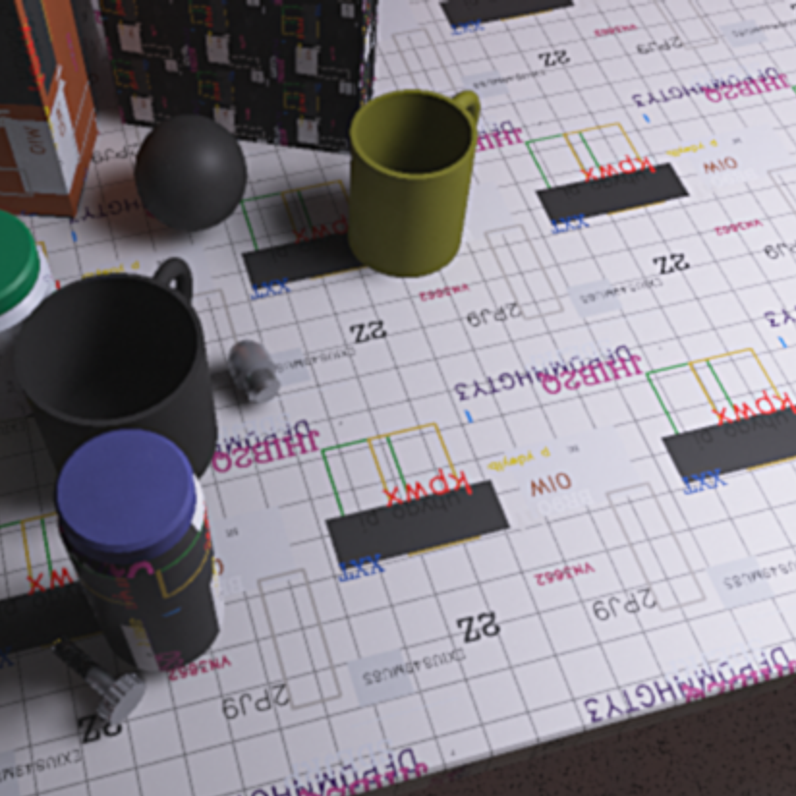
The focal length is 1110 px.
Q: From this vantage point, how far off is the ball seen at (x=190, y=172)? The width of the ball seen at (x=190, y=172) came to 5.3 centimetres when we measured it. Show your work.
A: Physical size = 5.3 cm (as stated)
Edge pixels: (134, 172), (246, 172)
Size in the image = 246 - 134 = 112 px
Distance from the camera = focal length * physical size / size in the image = 1110 * 5.3 / 112 = 52.5 cm
